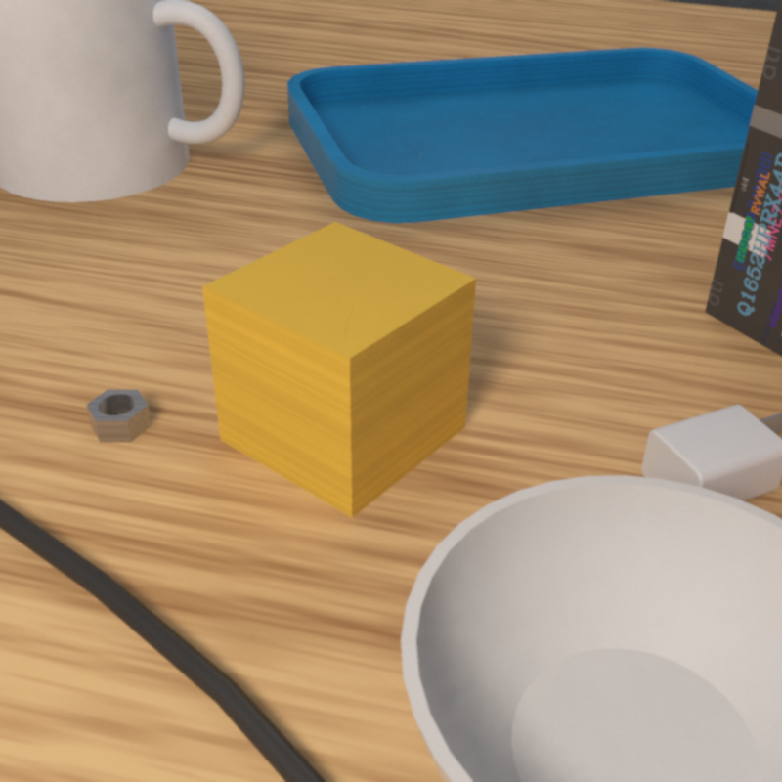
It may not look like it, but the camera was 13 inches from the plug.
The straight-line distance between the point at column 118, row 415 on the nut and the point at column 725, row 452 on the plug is 8.6 inches.
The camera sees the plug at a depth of 13 inches.
